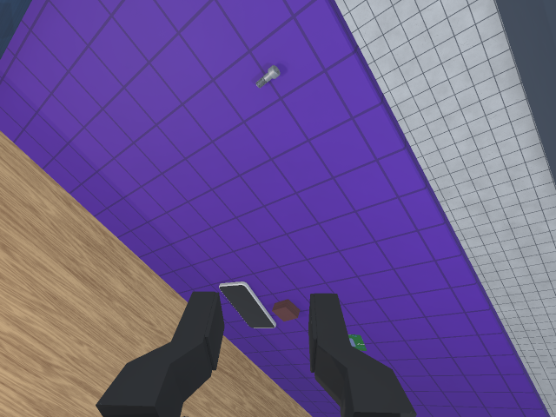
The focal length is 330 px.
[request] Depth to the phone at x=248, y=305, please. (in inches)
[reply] Roughly 26.3 inches
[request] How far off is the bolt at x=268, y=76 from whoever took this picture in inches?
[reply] Roughly 14.1 inches
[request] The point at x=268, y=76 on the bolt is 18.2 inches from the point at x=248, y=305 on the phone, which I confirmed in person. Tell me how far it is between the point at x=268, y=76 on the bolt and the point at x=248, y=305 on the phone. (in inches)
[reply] 18.2 inches
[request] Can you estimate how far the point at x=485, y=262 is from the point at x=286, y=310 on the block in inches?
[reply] Roughly 40.6 inches
